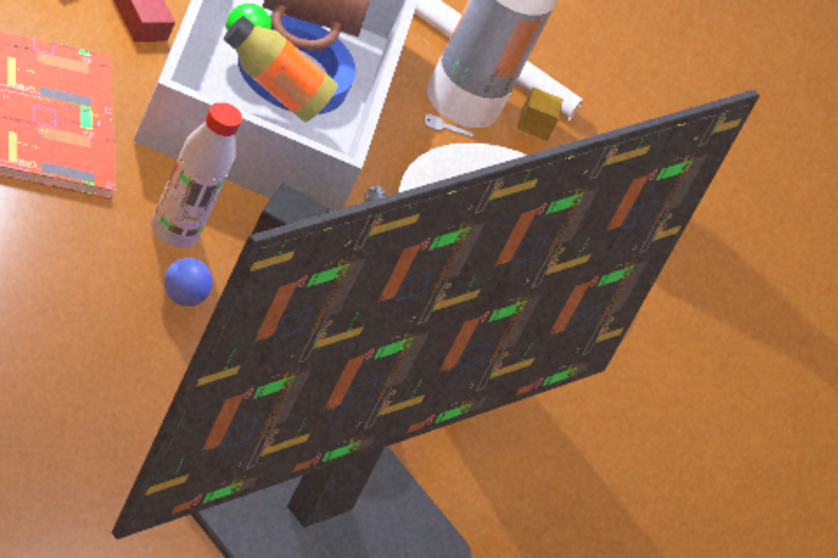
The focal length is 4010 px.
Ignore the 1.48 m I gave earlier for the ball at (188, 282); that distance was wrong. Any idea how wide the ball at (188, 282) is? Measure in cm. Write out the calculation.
Depth ≈ 352.5 cm
Edges: (165, 282), (212, 282)
Size in the image = 212 - 165 = 47 px
Actual size = depth · size in the image / focal length = 352.5 · 47 / 4010 = 4.1 cm
